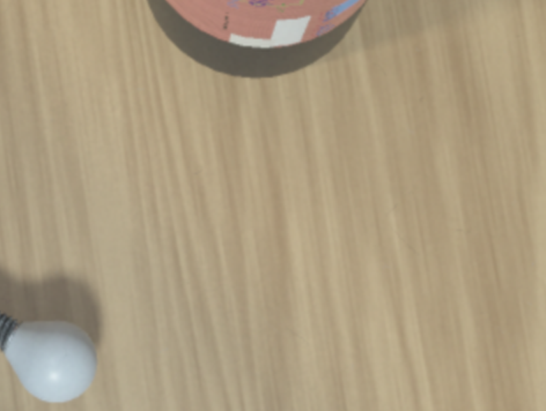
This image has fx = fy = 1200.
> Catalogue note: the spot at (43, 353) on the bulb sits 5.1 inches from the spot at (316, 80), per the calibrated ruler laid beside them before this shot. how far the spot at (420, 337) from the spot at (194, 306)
Roughly 3 inches
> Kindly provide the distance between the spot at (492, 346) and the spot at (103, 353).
Roughly 5.1 inches
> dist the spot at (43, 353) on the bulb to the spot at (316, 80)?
5.1 inches
